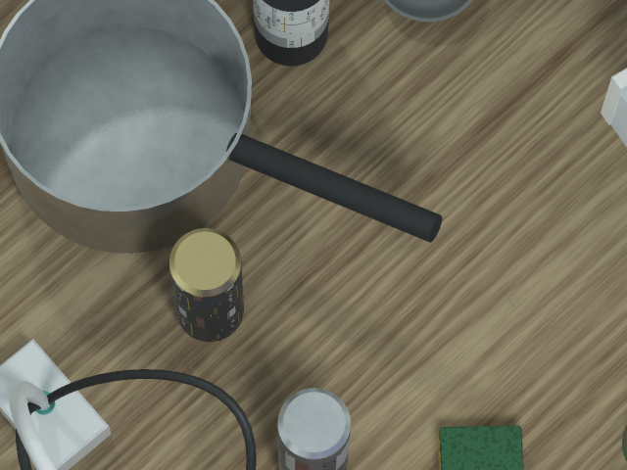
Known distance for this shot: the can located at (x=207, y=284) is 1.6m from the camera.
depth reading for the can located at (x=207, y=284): 1.6m
